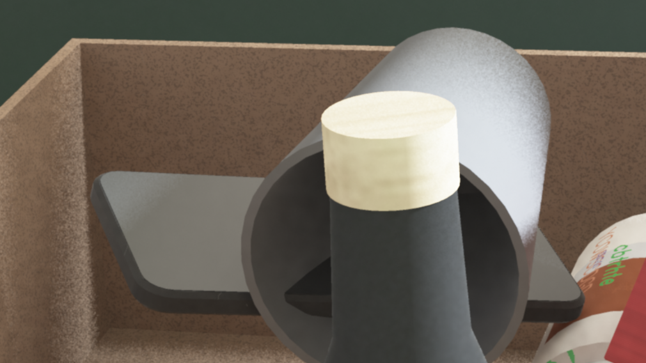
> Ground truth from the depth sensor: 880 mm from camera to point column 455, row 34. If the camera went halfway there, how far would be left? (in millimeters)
That would be 440 mm.
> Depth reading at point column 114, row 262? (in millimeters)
1053 mm.
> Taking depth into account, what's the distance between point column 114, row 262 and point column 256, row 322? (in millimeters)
60 mm
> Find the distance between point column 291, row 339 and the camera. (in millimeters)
It's 828 mm away.
